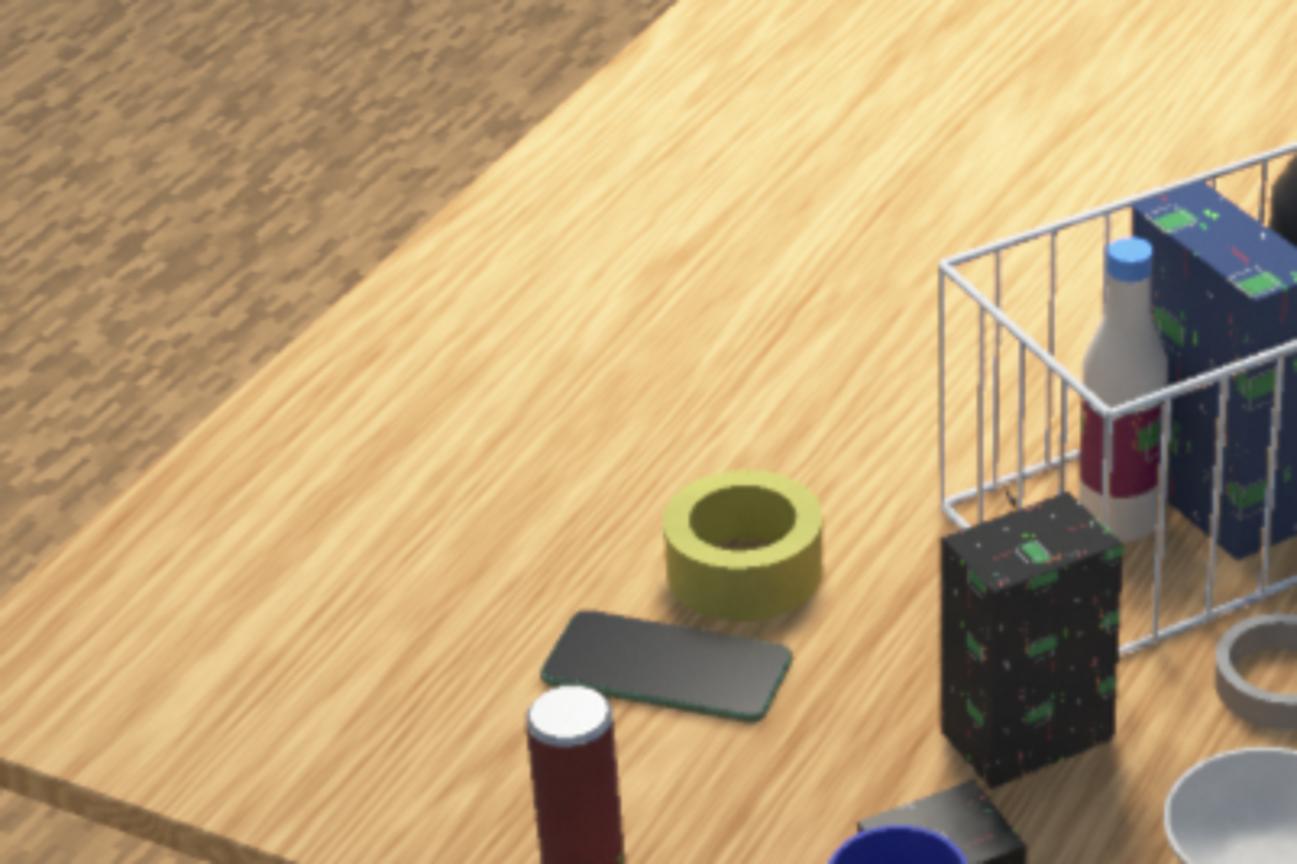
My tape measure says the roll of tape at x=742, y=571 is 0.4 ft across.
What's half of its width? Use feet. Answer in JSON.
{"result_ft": 0.2}
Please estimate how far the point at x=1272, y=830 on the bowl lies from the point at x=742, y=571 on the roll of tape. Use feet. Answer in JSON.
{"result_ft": 1.5}
